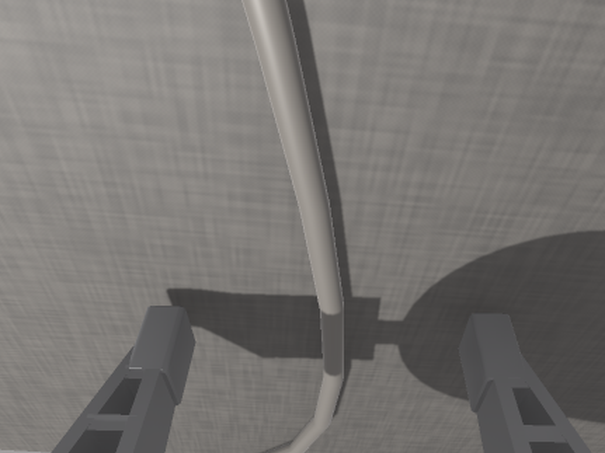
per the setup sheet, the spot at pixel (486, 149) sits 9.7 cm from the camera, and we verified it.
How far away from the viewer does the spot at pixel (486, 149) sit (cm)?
9.7 cm.

